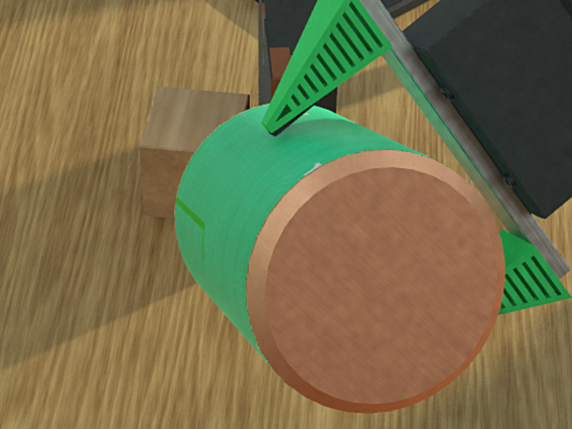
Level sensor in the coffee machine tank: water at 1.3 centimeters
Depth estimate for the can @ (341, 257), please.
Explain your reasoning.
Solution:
True span: about 7.2 cm
Endpoints: (276, 372), (393, 140)
Span in pixels = sqrt((393 - 276)^2 + (372 - 140)^2) = 260 px
Focal length: about 1600 px
Depth = focal length * true span / span in pixels = 1600 * 7.2 / 260 = 44.3 cm
